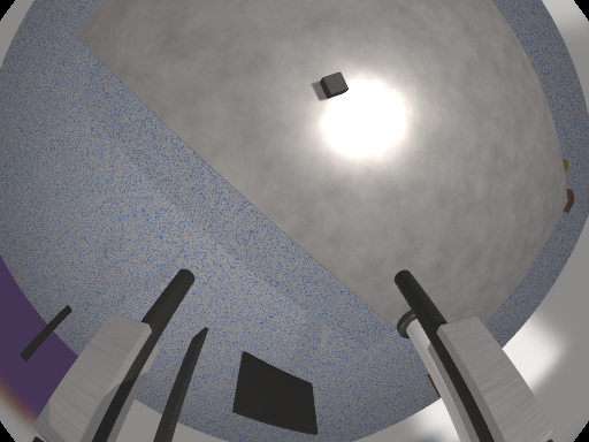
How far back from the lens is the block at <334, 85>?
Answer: ~10.6 inches
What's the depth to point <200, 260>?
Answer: ~52.7 inches
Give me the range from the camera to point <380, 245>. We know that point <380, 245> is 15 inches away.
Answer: 15 inches
